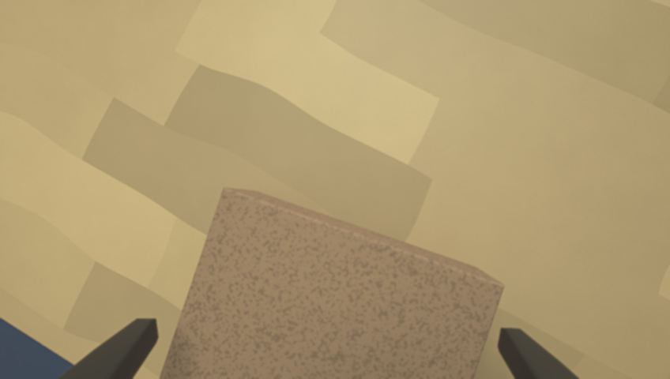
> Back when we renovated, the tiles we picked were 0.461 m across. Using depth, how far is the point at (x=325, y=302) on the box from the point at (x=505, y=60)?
My estimate is 0.122 m.
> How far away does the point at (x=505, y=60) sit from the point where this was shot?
The point at (x=505, y=60) sits about 0.16 m away.
